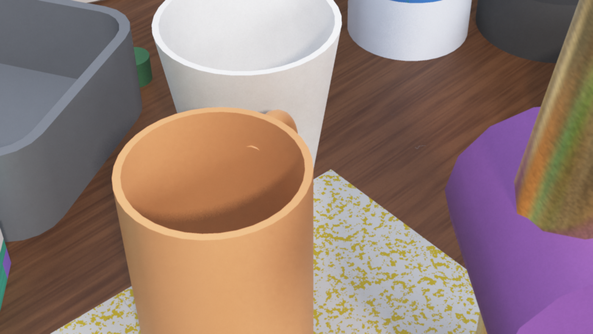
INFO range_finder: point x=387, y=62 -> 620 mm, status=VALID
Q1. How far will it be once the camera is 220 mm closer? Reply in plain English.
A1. That comes to 400 mm.

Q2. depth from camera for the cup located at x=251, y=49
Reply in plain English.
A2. The scene depth at the cup located at x=251, y=49 is 531 mm.

